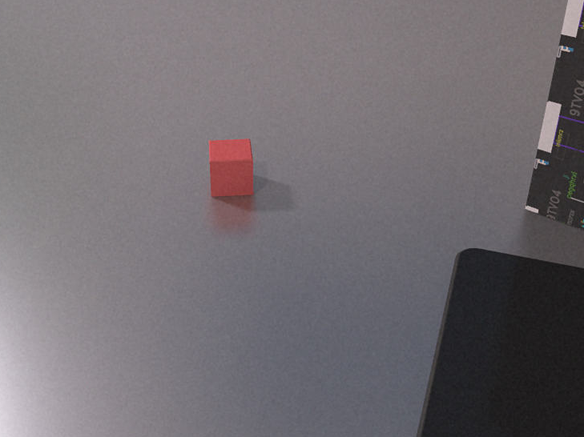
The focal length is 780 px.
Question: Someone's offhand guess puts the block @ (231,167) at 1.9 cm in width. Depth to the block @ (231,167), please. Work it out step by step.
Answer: Physical size: about 2.4 cm
Edge pixels: (210, 168), (253, 166)
Size in pixels = sqrt((253 - 210)^2 + (168 - 166)^2) = 43 px
Depth = focal length * physical size / size in pixels = 780 * 2.4 / 43 = 43.5 cm
